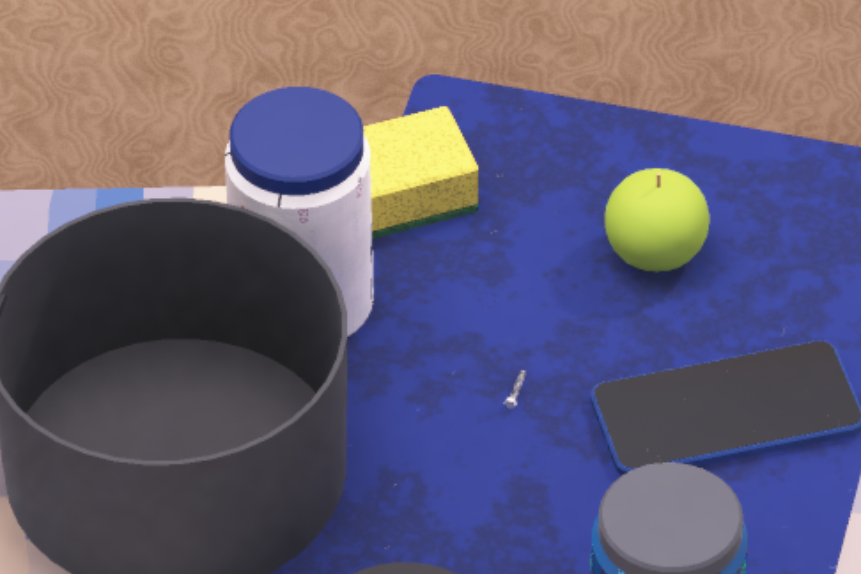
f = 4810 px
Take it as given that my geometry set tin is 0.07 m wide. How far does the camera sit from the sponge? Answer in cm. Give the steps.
Actual size ≈ 6.1 cm
Endpoints: (371, 182), (471, 157)
Apparent size = √((471 − 371)² + (182 − 157)²) = 103 px
Distance from the camera = focal length × actual size ÷ apparent size = 4810 × 6.1 ÷ 103 = 284.9 cm
